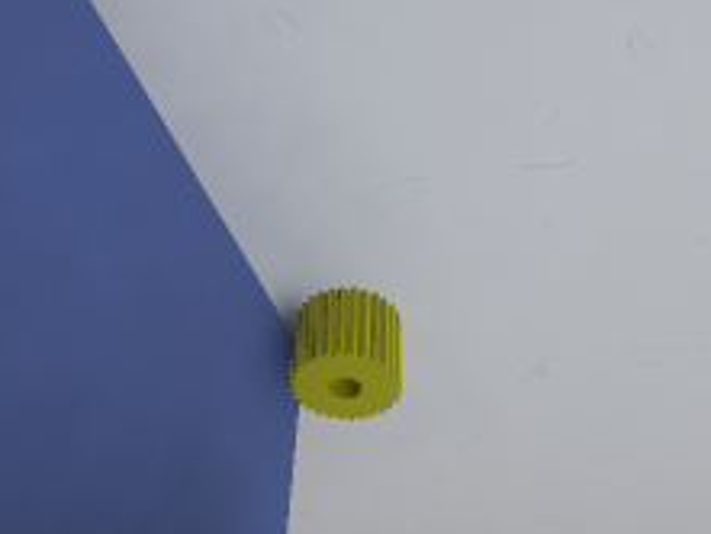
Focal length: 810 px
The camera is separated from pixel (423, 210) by 0.17 m.
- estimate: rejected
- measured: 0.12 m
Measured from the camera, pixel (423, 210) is 0.12 m away.
